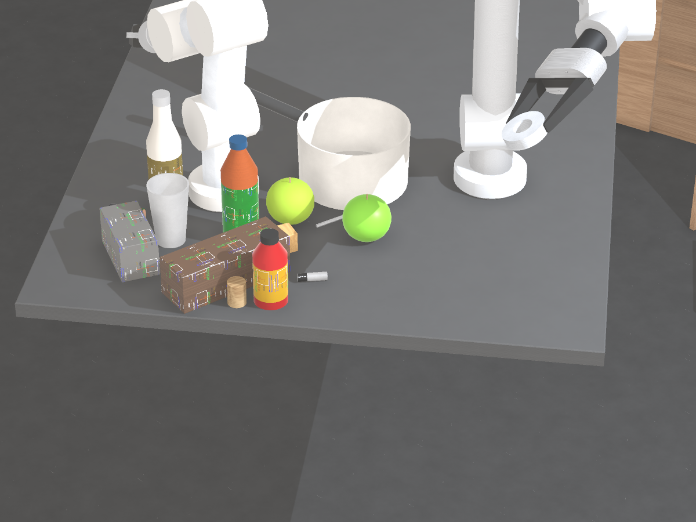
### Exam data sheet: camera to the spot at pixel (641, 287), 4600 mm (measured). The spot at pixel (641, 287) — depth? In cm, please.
460

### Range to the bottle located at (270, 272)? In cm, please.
317

